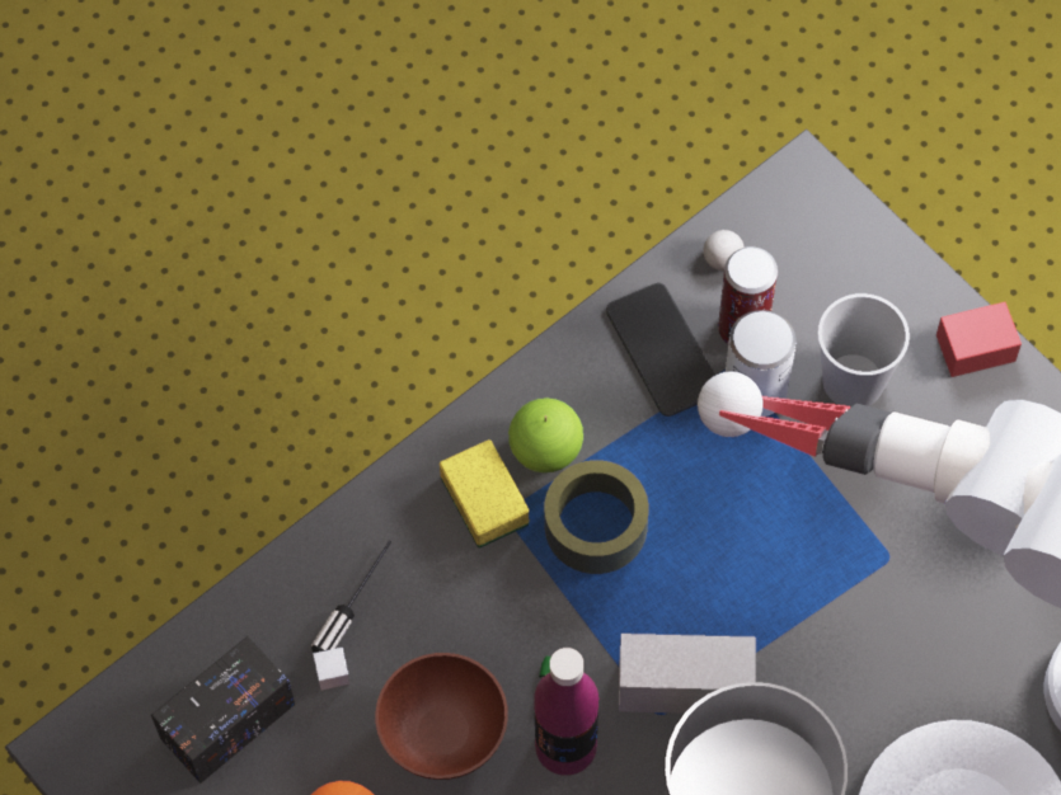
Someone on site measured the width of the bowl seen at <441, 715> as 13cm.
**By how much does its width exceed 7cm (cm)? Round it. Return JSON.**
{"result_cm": 6}

